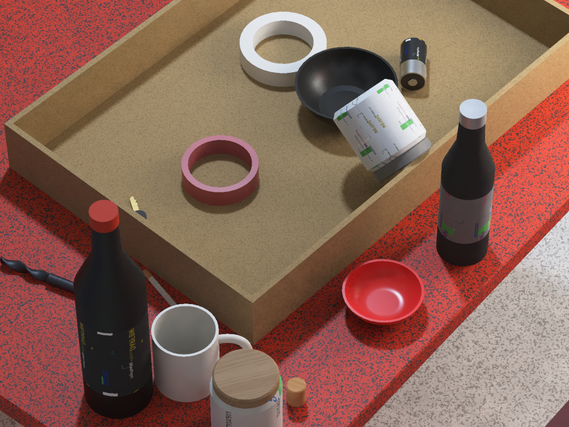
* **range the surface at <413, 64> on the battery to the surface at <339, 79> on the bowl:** 0.3 ft.
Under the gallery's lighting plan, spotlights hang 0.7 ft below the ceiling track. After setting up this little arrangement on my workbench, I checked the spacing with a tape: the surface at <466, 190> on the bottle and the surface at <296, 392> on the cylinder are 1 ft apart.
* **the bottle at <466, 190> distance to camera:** 9.2 ft.
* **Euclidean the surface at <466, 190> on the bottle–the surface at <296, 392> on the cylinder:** 1 ft.
